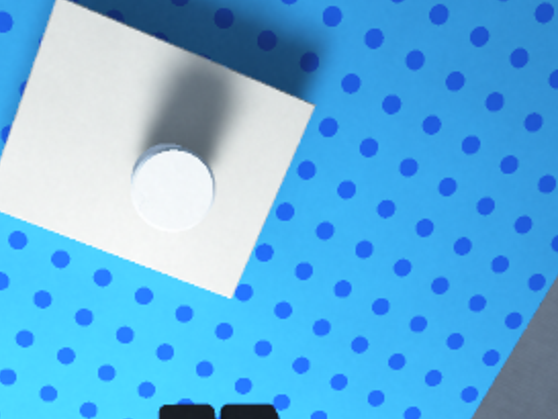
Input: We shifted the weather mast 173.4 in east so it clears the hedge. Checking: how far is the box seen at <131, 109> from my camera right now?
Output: 10 in.
